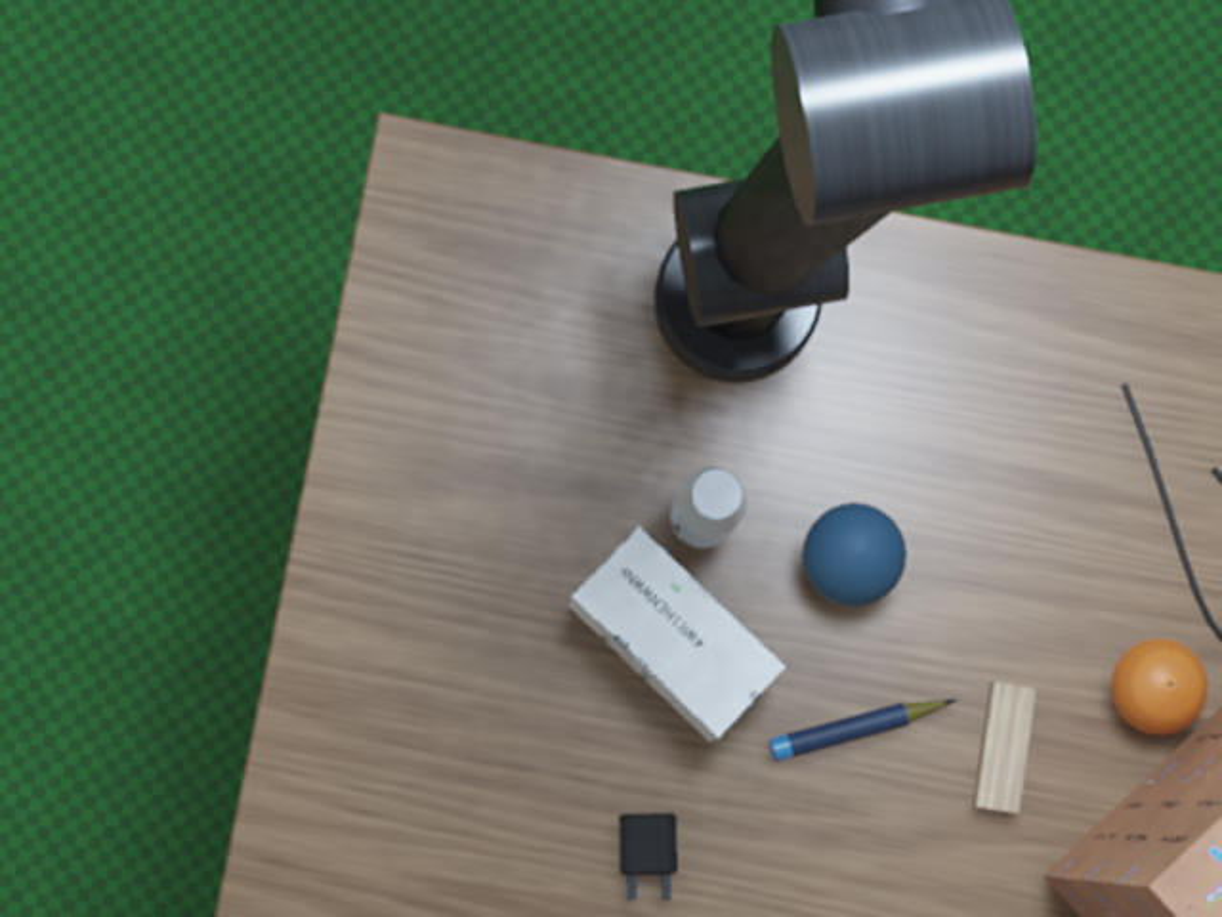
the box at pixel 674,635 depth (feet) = 6
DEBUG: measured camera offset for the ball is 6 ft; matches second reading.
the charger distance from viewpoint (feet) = 6
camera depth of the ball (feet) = 6
